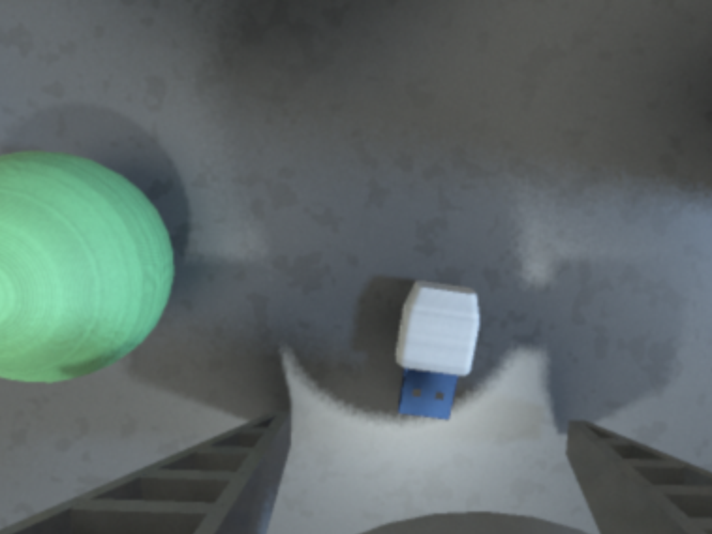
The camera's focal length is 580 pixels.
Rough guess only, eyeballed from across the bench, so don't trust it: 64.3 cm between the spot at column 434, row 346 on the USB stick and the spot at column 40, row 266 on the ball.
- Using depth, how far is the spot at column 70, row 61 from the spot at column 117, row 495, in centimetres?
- ~8.9 cm.
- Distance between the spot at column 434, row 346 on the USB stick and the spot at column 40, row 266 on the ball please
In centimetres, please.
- ~7.7 cm.
